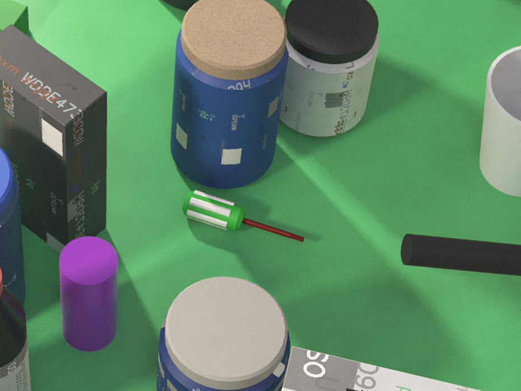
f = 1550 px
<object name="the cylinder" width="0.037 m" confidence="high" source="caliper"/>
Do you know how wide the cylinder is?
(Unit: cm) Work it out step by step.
Actual size = 3.7 cm (as stated)
So the width is 3.7 cm.
